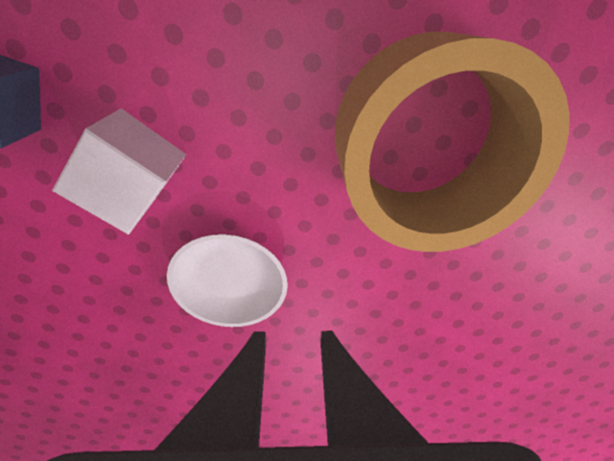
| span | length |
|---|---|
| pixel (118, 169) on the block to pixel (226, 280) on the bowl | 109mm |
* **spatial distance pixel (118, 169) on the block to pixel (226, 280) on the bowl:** 109mm.
